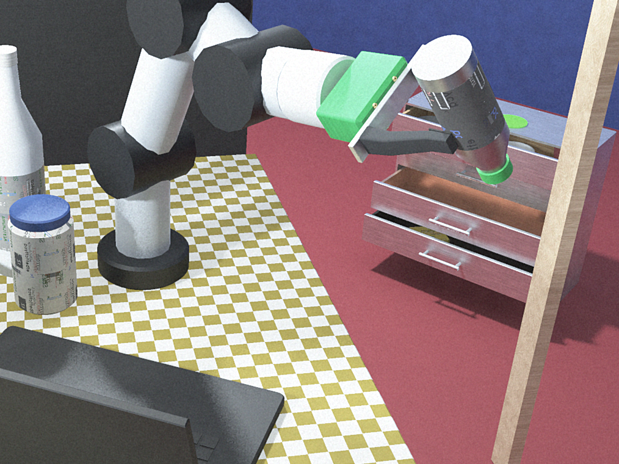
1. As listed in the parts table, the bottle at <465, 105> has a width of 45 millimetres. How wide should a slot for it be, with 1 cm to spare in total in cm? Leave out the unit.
5.5
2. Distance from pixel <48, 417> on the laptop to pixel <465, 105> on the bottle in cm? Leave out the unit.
39.5
